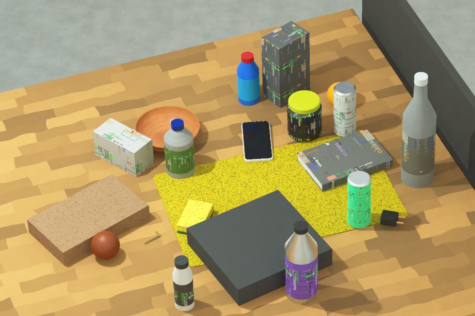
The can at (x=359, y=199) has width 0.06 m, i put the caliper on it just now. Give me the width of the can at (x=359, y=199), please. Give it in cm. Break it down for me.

Physical size ~ 6.0 cm, as given
Answer: 6.0 cm
